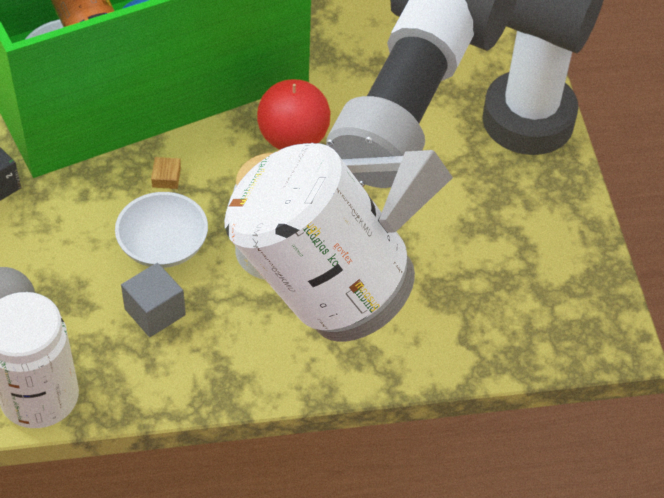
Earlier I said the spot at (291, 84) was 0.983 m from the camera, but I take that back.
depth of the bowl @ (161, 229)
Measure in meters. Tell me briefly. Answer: It's about 1.323 m away.
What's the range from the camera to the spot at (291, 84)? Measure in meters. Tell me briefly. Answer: Estimated at 1.359 m.
